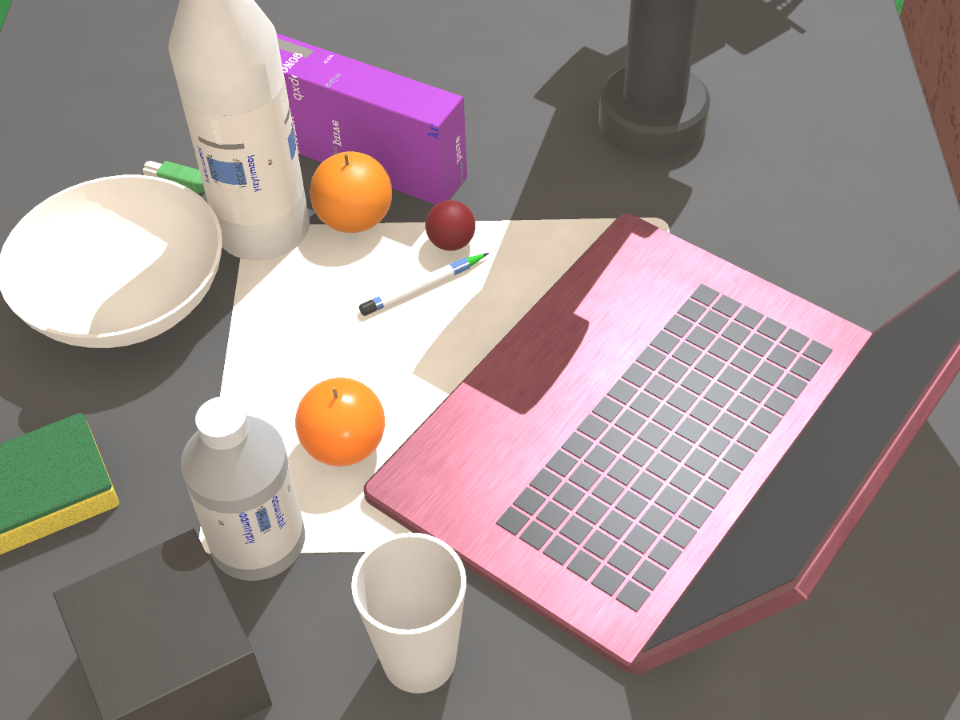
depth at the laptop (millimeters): 913
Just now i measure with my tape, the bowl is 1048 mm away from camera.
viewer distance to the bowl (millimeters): 1048
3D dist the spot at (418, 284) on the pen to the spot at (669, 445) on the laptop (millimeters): 238
